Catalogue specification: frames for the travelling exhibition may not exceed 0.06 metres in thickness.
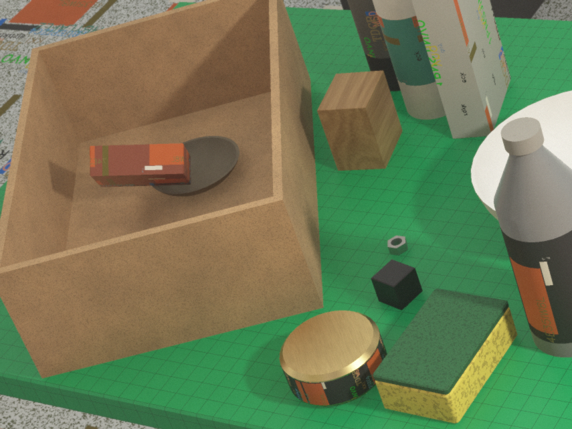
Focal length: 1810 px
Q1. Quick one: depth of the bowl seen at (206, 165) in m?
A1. roughly 1.79 metres

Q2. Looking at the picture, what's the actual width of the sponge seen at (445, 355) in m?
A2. roughly 0.08 metres

